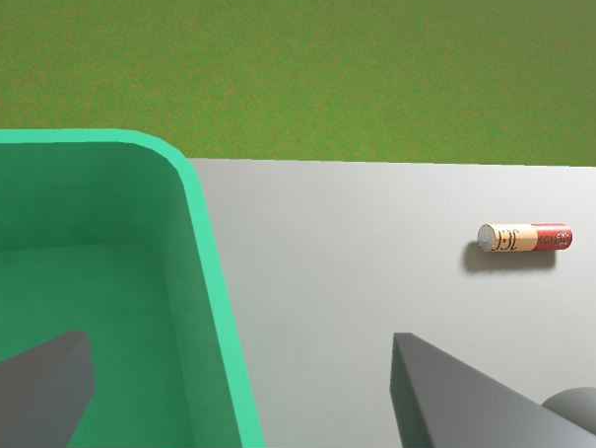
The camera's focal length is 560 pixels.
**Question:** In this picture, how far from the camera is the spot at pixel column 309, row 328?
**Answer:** 302 mm

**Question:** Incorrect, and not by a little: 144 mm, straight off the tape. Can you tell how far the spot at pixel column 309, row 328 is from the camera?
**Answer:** 144 mm

